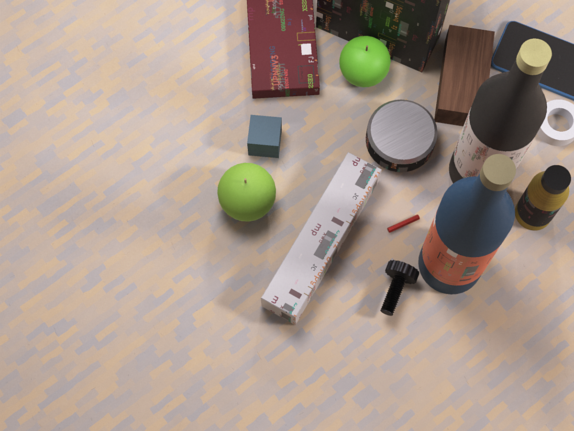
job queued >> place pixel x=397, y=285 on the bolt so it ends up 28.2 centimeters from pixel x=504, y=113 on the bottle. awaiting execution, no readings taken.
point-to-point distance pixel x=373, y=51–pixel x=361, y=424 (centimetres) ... 44.3
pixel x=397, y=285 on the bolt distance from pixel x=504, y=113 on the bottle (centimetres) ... 24.7
